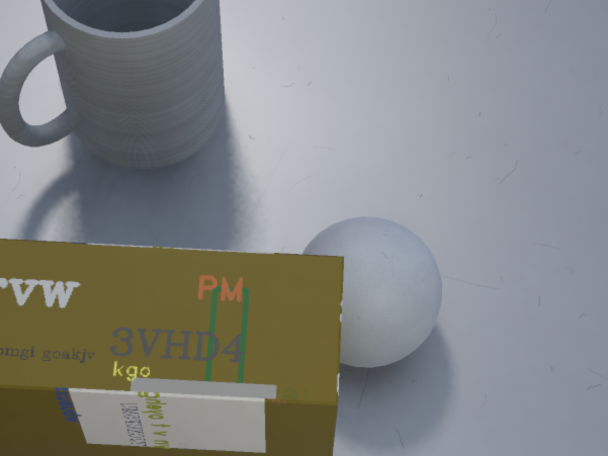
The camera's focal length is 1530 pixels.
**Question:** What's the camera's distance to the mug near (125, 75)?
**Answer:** About 66.3 cm

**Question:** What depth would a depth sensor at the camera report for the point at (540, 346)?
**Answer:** About 70.2 cm

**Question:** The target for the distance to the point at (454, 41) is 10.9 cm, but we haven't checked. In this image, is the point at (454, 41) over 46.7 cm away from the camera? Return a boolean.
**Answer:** True

